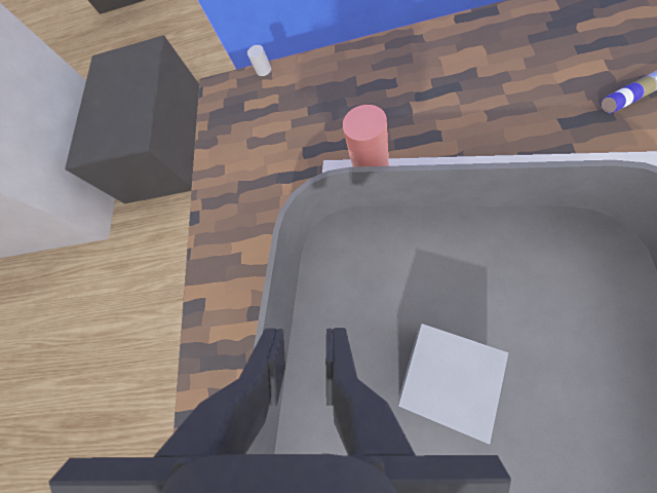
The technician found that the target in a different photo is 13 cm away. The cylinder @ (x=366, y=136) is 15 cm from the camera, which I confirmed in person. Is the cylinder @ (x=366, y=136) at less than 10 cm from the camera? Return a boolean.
False
